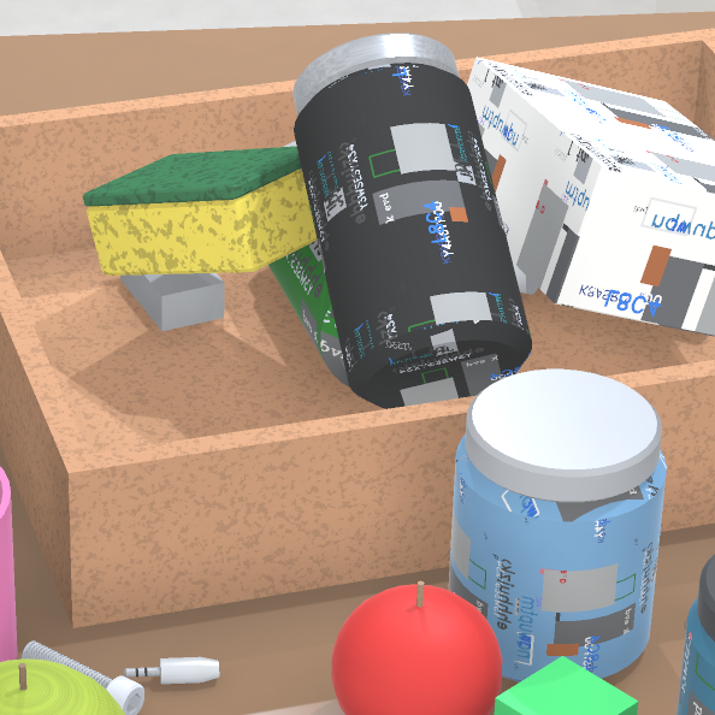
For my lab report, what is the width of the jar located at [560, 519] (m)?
0.078 m
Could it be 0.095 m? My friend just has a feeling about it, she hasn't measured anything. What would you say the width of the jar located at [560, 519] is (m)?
0.078 m
